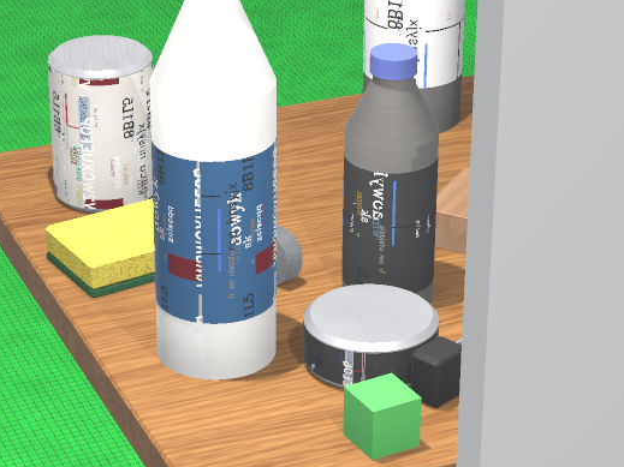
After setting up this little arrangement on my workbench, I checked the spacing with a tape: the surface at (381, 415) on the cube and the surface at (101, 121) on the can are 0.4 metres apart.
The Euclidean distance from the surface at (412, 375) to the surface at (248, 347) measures 0.1 metres.
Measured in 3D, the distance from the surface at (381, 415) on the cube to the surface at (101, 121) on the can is 0.4 metres.
